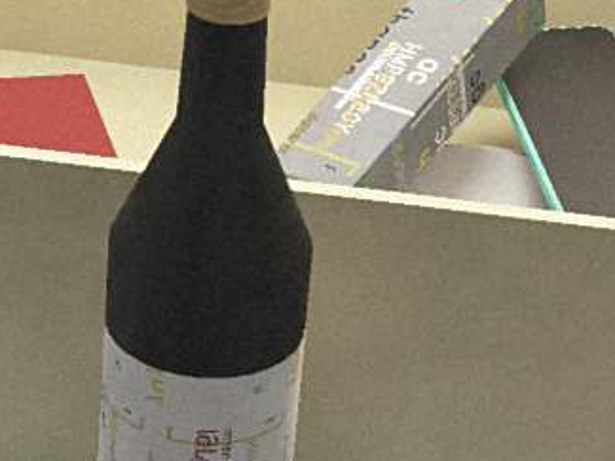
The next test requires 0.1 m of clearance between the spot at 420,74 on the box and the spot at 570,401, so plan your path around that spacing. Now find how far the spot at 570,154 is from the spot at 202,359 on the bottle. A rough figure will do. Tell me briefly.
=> Roughly 0.41 m.
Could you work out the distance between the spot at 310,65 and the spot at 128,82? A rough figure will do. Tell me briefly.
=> Roughly 0.1 m.
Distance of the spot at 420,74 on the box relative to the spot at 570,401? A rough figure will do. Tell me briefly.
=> Around 0.25 m, point to point.
